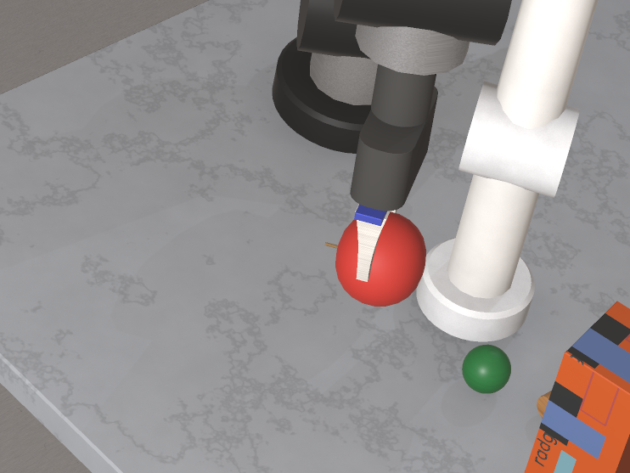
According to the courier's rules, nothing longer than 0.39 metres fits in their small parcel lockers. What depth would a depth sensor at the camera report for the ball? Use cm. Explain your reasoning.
Physical size ≈ 3.9 cm
Edge pixels: (462, 369), (510, 369)
Size in pixels = 510 - 462 = 48 px
Focal length ≈ 2640 px
Depth = focal length × physical size / size in pixels = 2640 × 3.9 / 48 = 214.5 cm
